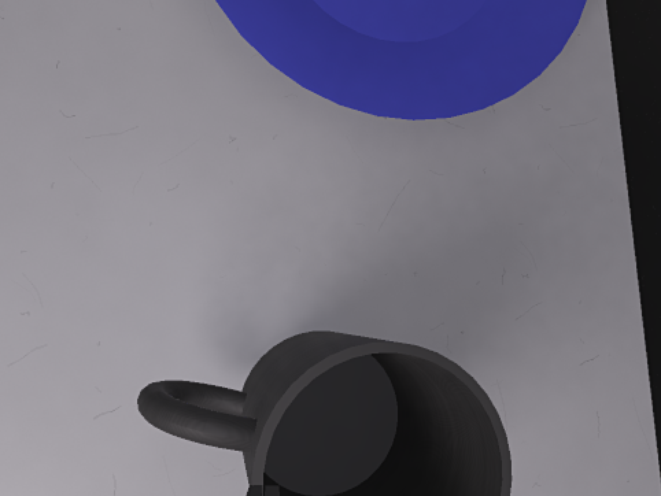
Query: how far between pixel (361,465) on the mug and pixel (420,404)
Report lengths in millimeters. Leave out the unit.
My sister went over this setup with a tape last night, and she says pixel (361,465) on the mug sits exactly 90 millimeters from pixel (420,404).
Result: 90
